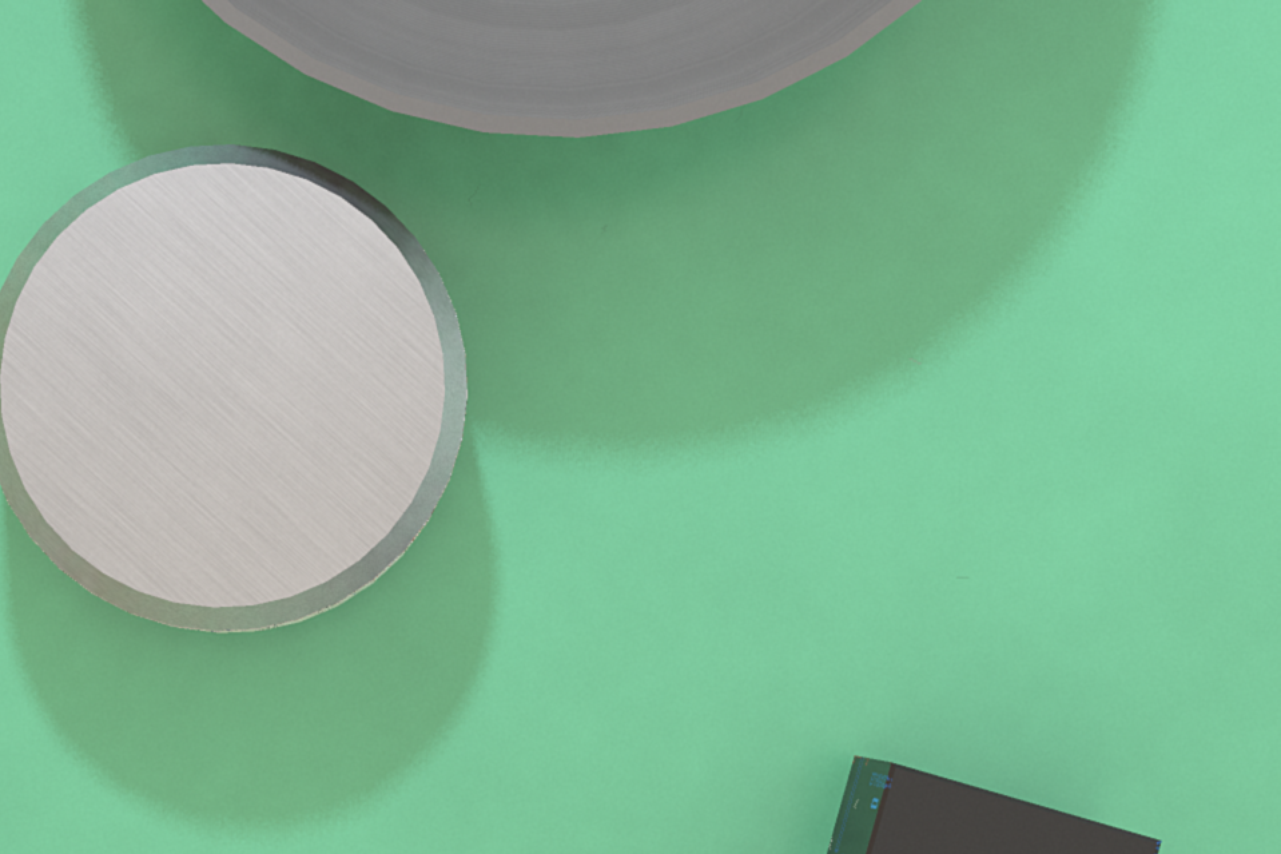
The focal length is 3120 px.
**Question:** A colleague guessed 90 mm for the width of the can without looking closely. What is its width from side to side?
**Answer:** 84 mm

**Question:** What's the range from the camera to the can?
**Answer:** 540 mm

